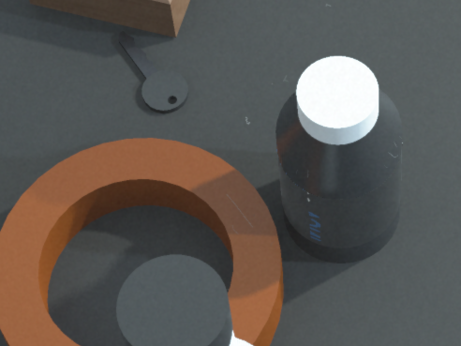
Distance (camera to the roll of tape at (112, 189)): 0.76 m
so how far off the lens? 0.76 m.
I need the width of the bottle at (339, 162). Approx. 0.047 m.
